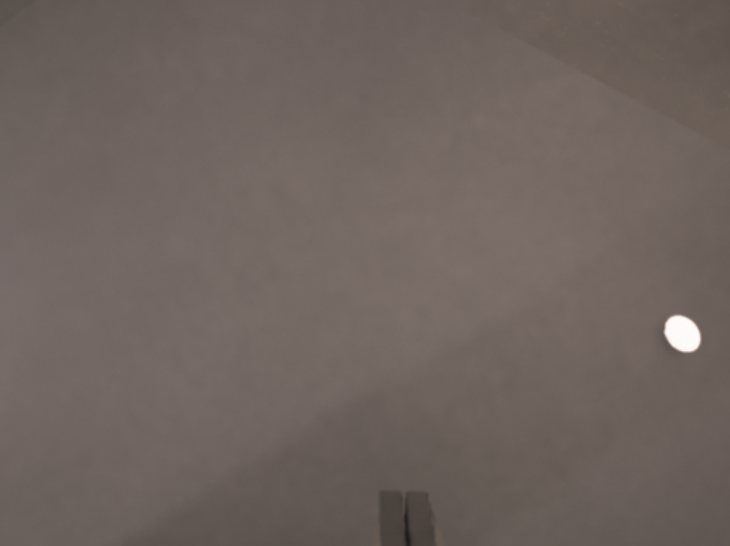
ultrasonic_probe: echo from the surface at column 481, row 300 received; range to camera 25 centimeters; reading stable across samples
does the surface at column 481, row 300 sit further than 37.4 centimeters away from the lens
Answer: no
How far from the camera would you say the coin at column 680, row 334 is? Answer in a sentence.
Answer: The depth is 25.3 centimeters.
